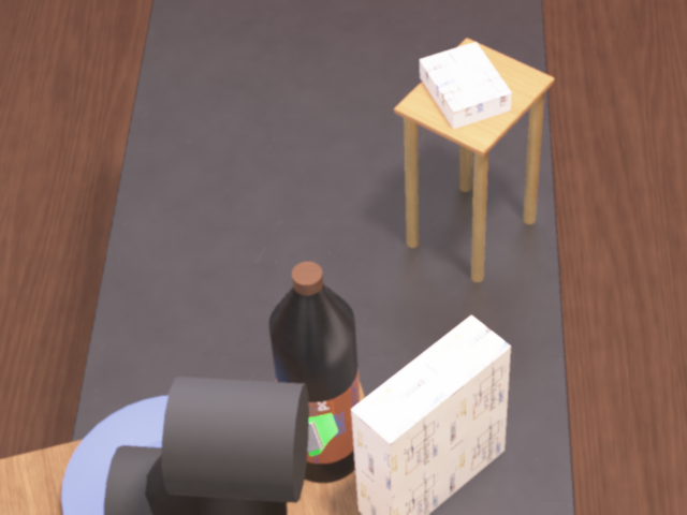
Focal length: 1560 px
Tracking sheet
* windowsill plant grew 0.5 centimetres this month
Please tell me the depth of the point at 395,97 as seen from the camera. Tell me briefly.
Depth: 213 centimetres.
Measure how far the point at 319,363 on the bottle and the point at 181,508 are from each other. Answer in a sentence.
The distance is about 44 centimetres.
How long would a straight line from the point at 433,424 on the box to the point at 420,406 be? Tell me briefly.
Estimated: 3.1 centimetres.
